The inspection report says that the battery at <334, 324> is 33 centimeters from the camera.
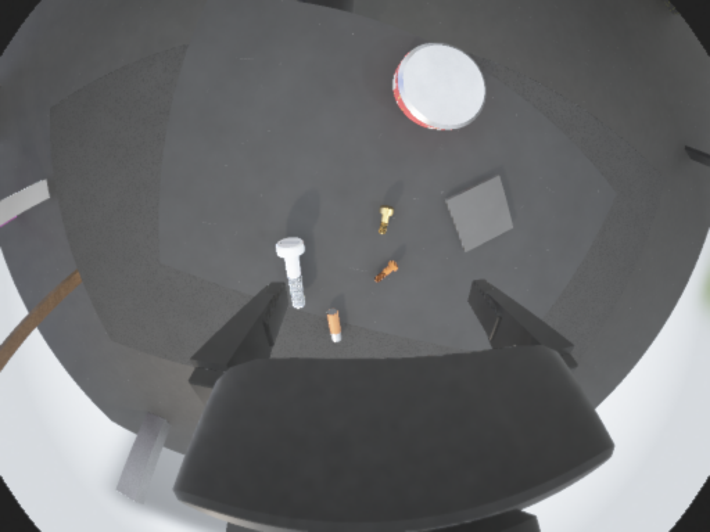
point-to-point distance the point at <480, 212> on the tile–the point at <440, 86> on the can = 14.6 centimeters
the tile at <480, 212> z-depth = 26.2 centimeters
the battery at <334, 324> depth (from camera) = 33 centimeters
